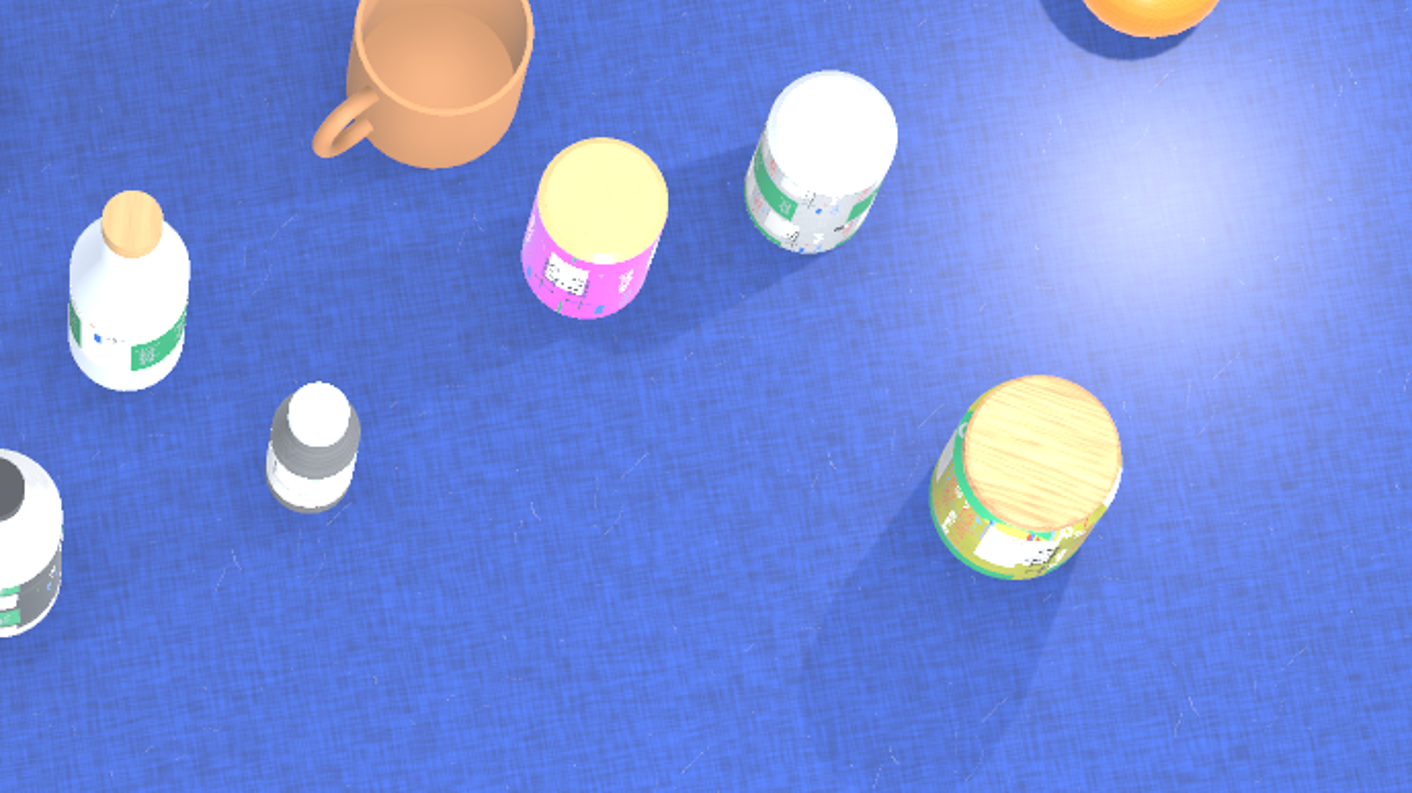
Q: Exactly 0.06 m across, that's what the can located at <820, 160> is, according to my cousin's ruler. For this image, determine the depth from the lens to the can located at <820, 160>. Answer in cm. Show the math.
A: Real size: about 6.0 cm (given)
Edge pixels: (762, 138), (880, 186)
Size in pixels = sqrt((880 - 762)^2 + (186 - 138)^2) = 127 px
Focal length: about 6540 px
Distance from the camera = focal length * real size / size in pixels = 6540 * 6.0 / 127 = 309.0 cm
